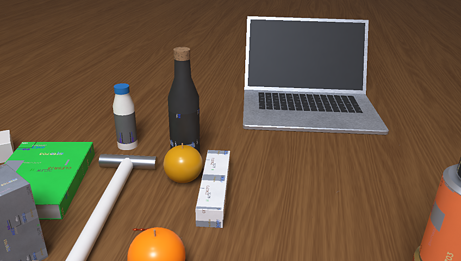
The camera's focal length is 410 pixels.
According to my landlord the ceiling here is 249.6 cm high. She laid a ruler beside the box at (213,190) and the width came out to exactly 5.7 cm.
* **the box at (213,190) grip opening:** 5.7 cm
